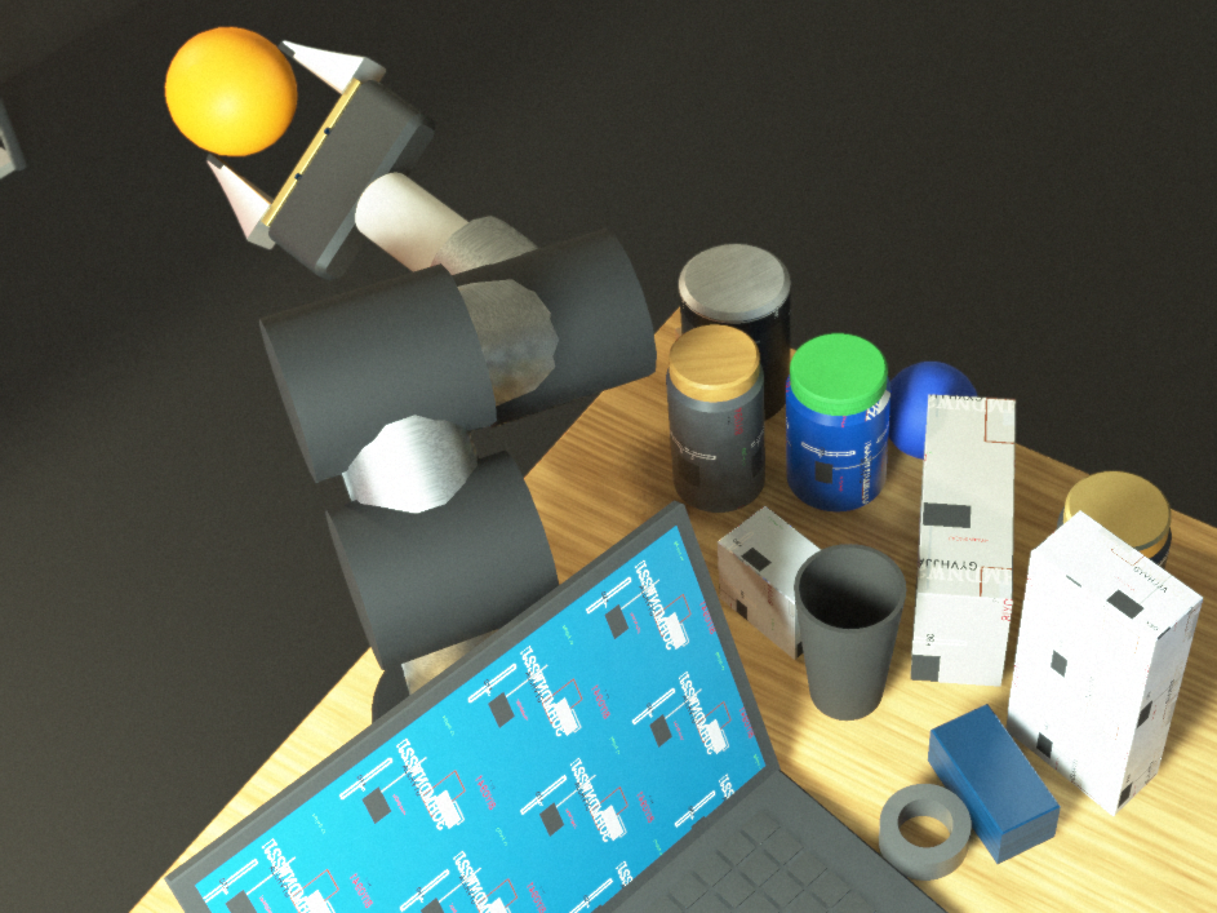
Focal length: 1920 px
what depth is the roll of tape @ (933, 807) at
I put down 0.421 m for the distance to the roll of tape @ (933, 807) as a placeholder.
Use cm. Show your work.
True size ≈ 5.2 cm
Edge pixels: (879, 832), (969, 832)
Apparent size = 969 - 879 = 90 px
Depth = focal length · true size / apparent size = 1920 · 5.2 / 90 = 110.9 cm
